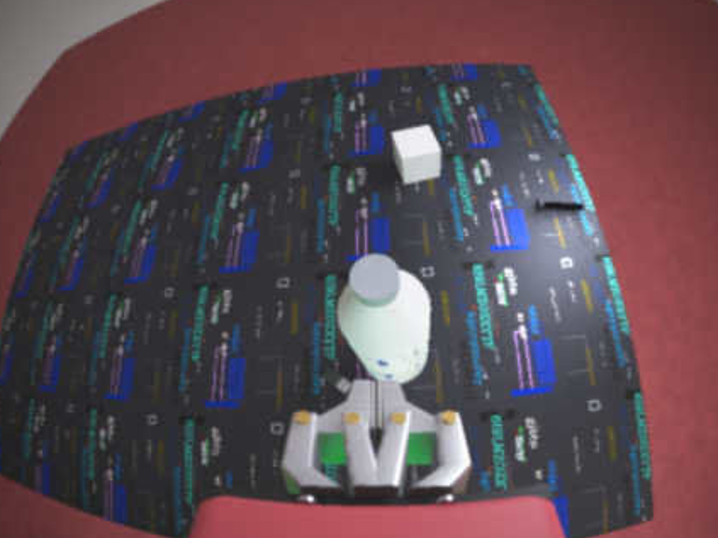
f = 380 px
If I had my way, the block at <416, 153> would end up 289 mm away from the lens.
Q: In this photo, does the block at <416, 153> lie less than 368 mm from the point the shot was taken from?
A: No
